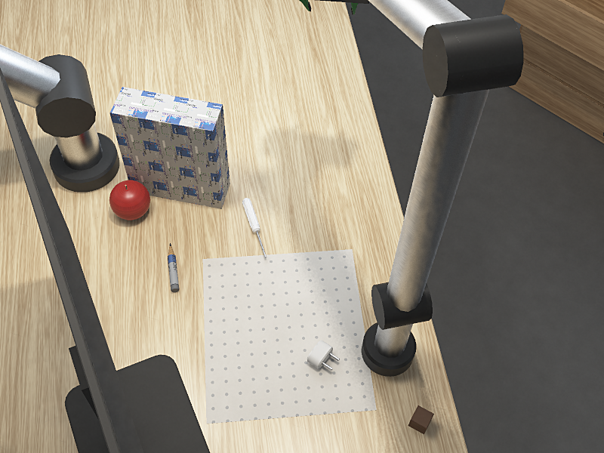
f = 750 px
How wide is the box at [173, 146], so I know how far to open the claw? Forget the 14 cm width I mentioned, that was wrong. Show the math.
Distance ~ 122.8 cm
Edges: (117, 138), (227, 157)
Apparent size = sqrt((227 - 117)**2 + (157 - 138)**2) = 112 px
Real size = distance * apparent size / focal length = 122.8 * 112 / 750 = 18.3 cm
